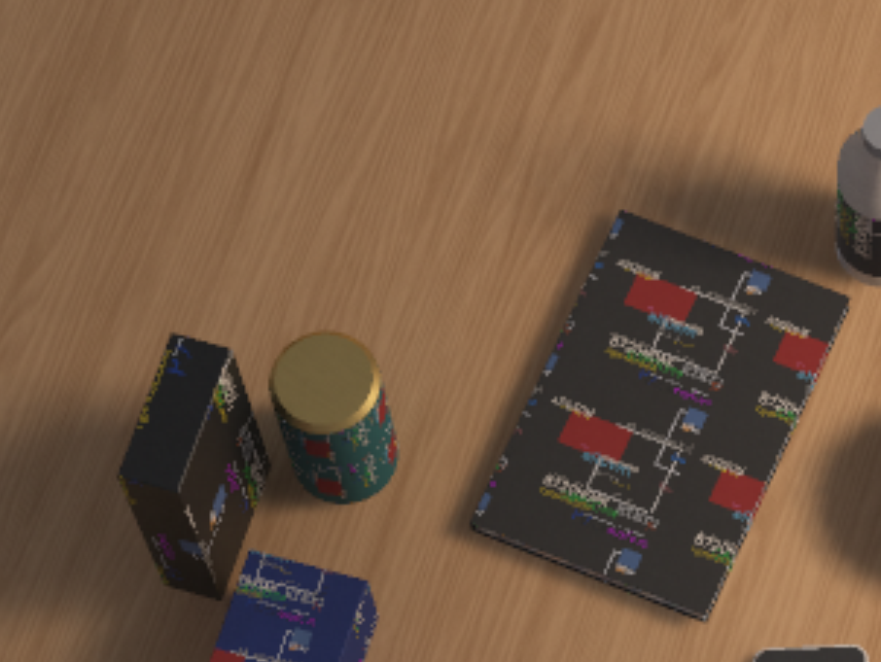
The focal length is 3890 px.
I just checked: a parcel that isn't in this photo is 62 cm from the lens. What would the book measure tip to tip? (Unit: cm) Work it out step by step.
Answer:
Distance ≈ 240.5 cm
Edge pixels: (586, 576), (732, 254)
Span in pixels = √((732 − 586)² + (576 − 254)²) = 354 px
Actual span = distance × span in pixels / focal length = 240.5 × 354 / 3890 = 21.9 cm
